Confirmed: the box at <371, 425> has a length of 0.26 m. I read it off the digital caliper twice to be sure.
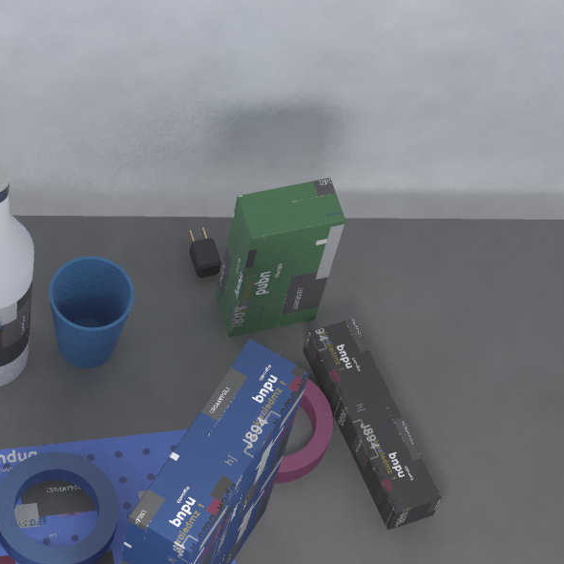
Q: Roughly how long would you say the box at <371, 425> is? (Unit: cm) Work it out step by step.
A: Physical size ≈ 26.0 cm, as given
No estimate is needed, so the answer is 26.0 cm.
